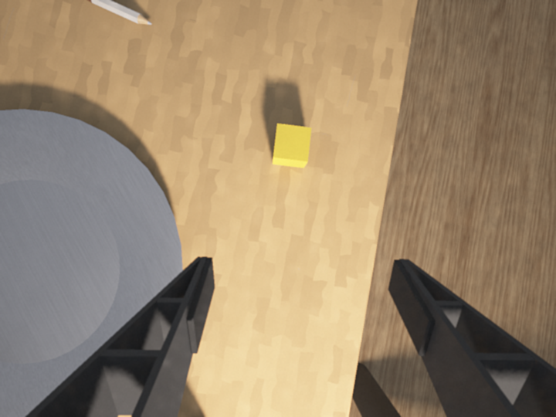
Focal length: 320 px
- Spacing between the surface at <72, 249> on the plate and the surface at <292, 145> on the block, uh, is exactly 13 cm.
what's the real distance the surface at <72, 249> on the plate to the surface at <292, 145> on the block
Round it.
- 13 cm
